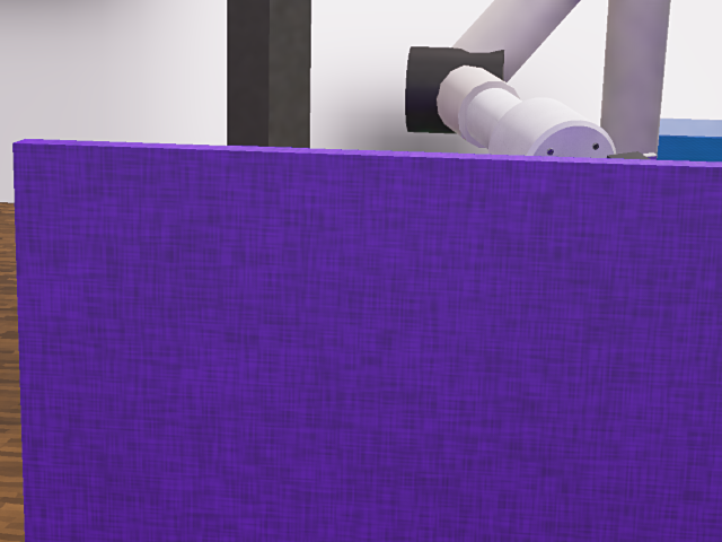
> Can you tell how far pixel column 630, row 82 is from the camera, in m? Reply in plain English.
Depth: 1.267 metres.
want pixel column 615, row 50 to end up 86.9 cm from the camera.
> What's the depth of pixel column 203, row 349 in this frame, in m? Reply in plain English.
The camera is 0.76 metres from pixel column 203, row 349.
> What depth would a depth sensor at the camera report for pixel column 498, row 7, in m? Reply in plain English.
Close to 1.151 metres.
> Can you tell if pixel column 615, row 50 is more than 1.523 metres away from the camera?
No
